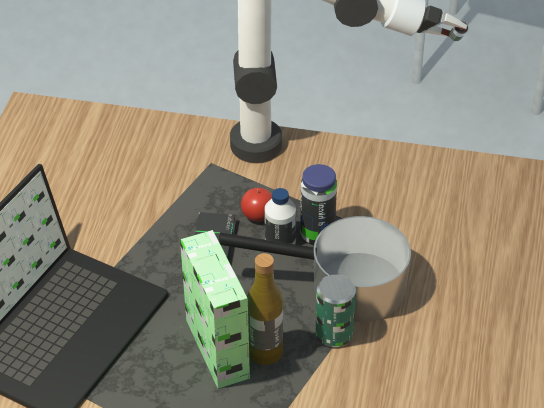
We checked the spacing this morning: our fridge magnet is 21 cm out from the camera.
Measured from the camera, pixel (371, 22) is 439 cm away.
